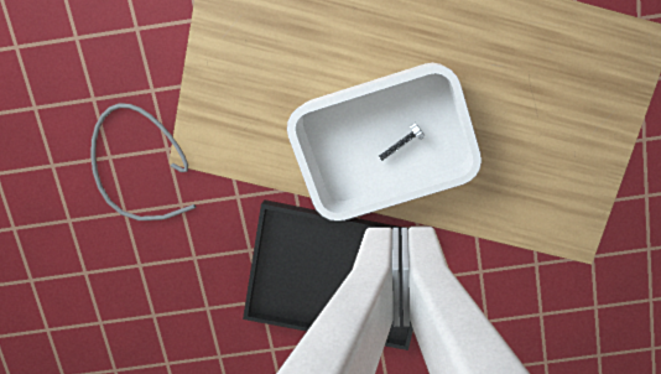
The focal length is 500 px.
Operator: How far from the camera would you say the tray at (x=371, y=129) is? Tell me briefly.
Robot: It's roughly 40.9 cm from the lens.
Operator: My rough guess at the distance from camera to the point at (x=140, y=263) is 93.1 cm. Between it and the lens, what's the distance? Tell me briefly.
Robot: It's about 47.6 cm away.
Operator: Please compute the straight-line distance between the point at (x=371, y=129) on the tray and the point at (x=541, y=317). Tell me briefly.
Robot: Looks like 22.9 cm.
